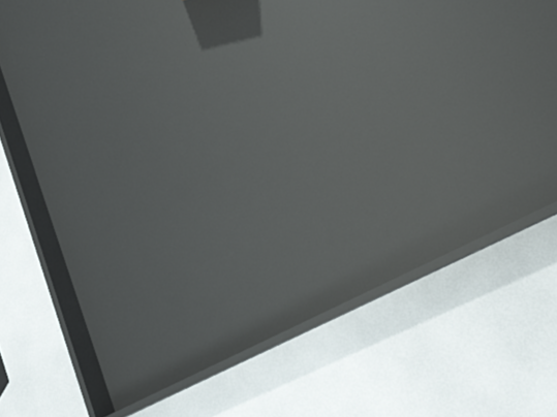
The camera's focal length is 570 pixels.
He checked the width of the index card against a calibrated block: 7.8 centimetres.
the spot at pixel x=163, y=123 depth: 24.6 centimetres
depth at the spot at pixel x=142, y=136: 25 centimetres
